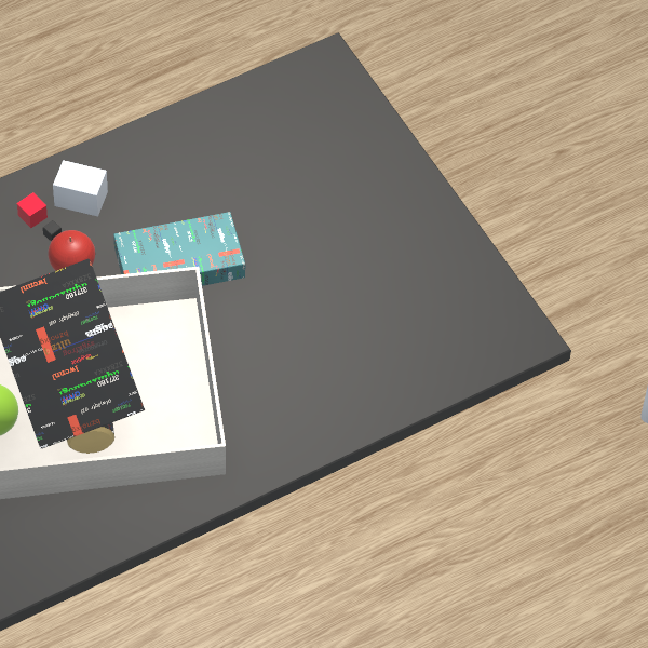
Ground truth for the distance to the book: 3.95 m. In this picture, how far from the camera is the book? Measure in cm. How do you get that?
Depth = 395.0 cm (given)
So the depth is 395.0 cm.
